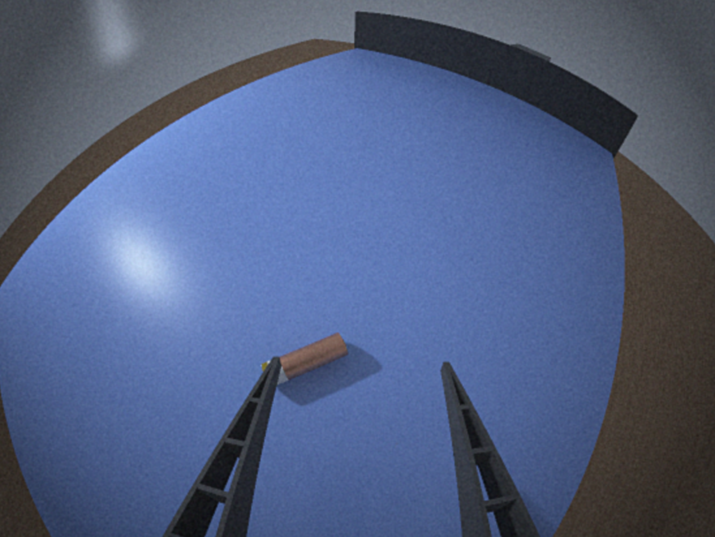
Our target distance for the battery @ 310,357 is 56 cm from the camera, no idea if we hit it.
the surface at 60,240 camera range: 30 cm
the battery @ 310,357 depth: 21 cm
